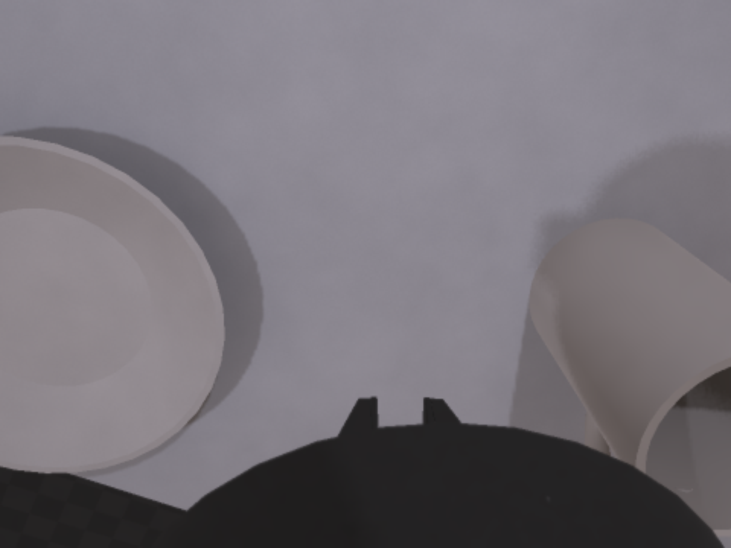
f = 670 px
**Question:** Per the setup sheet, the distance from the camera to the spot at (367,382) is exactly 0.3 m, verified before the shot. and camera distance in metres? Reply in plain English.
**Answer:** Using the given value, 0.3 m.

